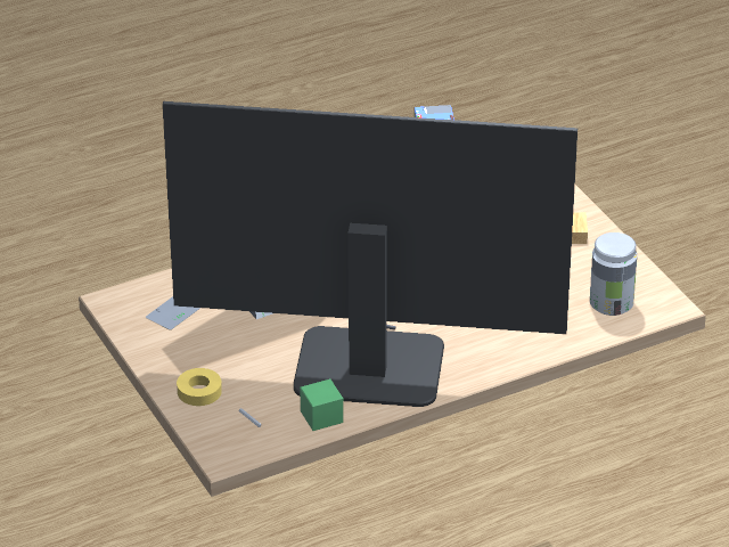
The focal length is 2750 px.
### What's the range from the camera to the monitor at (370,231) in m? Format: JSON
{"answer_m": 4.05}

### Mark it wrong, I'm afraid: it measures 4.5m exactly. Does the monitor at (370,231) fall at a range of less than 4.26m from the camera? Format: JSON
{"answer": false}

